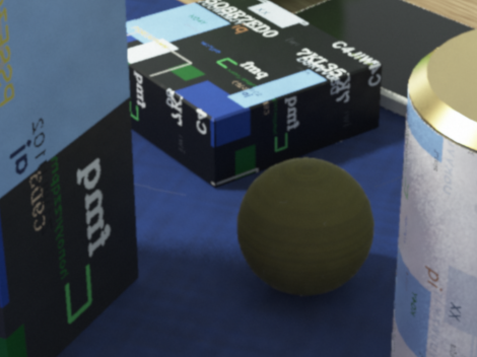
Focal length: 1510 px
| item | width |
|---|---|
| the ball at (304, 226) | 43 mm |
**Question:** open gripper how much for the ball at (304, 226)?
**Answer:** 43 mm

